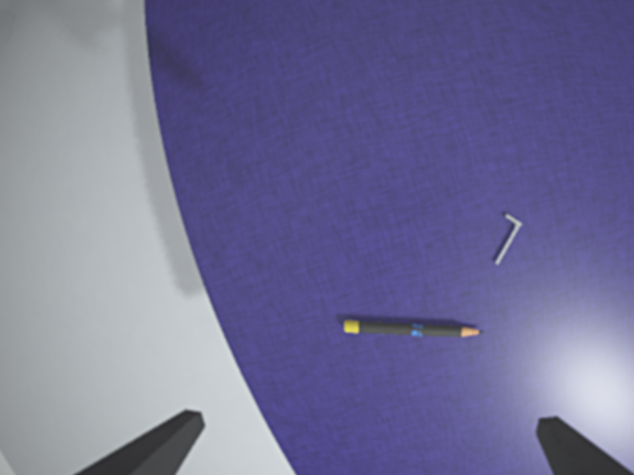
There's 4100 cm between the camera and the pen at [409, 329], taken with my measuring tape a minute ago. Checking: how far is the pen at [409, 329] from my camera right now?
About 27.1 cm, going by the photo. Is 4100 cm a typo?
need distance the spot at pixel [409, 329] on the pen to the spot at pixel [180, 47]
Looks like 36.4 cm.
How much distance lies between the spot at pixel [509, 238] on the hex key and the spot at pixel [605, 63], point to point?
Just about 20.8 cm.
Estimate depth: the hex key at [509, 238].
Approximately 24.9 cm.
